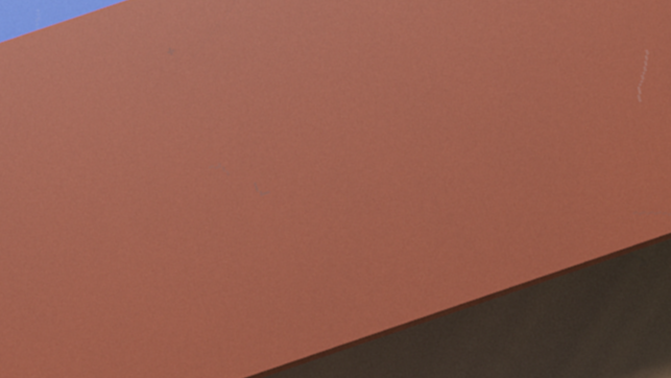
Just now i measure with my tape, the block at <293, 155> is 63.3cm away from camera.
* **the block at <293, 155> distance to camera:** 63.3cm
